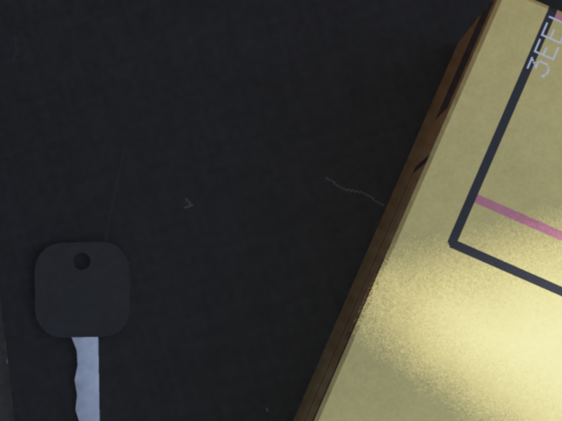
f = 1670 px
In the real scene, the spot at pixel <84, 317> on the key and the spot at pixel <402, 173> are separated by 81 mm, point to point.
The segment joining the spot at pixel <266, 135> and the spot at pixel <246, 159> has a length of 7 mm.
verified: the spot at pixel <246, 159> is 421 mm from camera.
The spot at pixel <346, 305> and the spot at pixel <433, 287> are 59 mm apart.
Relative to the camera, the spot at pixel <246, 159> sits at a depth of 421 mm.
